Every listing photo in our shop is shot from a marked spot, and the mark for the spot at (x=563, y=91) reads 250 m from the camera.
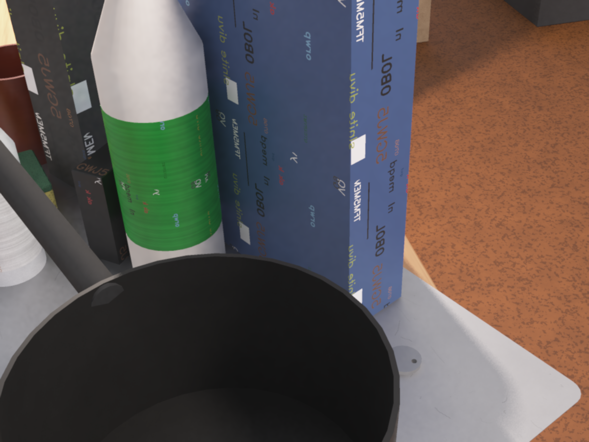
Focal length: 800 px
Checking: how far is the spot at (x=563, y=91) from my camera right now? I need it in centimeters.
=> It looks closer to 252 centimetres, so I'd double-check that 250 m.
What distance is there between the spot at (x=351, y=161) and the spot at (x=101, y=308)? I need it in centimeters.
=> About 17.4 centimetres
